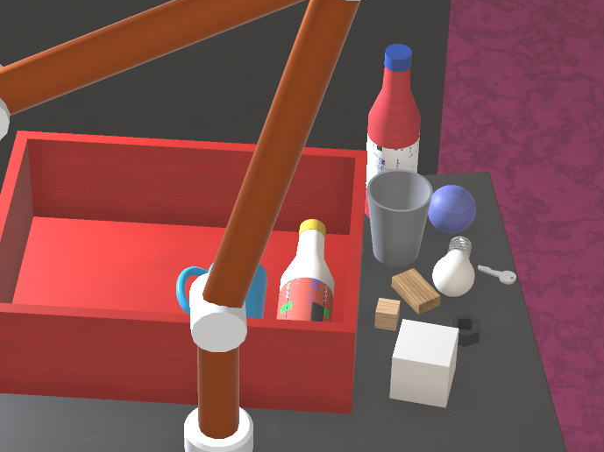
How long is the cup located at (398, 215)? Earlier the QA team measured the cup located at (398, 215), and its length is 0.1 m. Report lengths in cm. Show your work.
Physical span ~ 10.0 cm (given)
No estimate is needed, so the answer is 10.0 cm.
